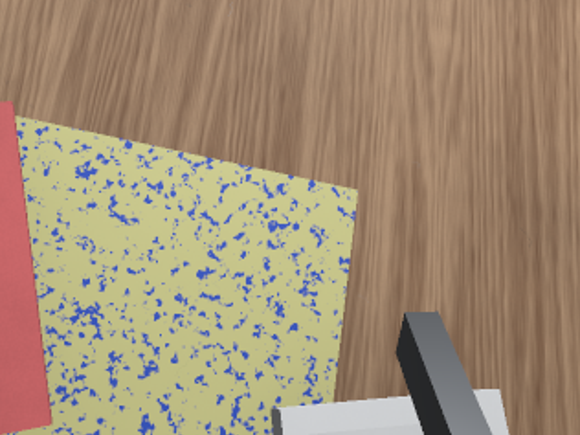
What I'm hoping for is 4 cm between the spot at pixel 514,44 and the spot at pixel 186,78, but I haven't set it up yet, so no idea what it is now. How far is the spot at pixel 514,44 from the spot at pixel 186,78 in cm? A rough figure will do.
13
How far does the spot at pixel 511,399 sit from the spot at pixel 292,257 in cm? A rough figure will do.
8
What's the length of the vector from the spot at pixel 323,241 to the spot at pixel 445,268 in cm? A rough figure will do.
4
